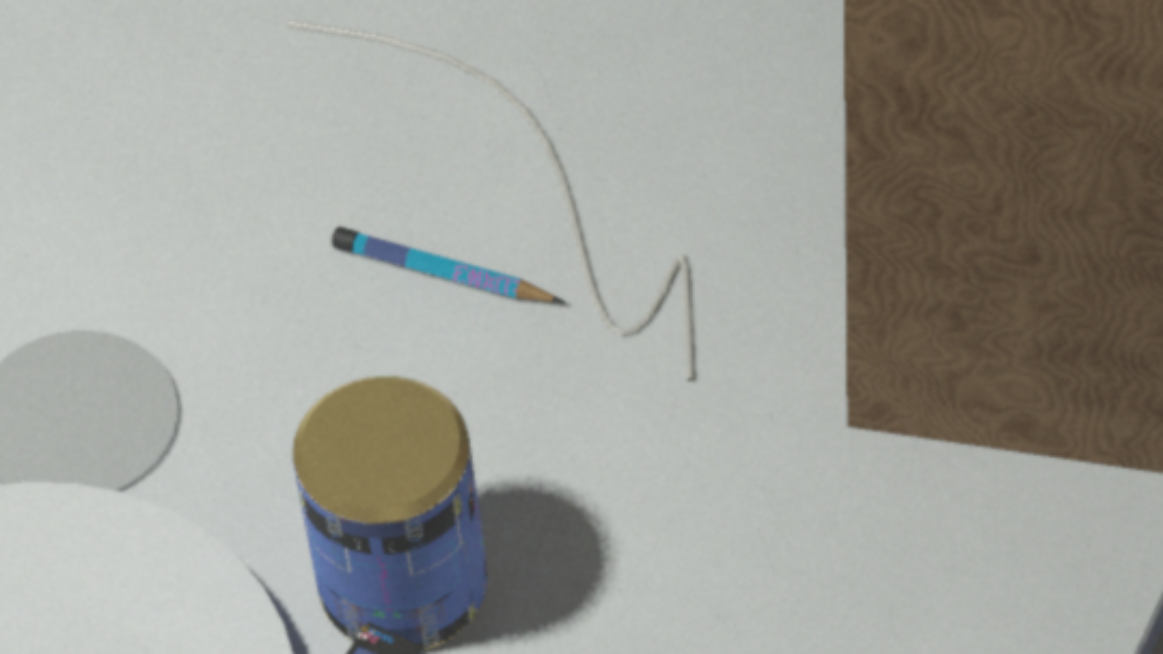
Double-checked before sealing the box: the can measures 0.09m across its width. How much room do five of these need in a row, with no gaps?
0.45m

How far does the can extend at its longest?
approx. 0.15m

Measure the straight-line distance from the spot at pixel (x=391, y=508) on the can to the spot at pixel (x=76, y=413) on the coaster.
approx. 0.28m

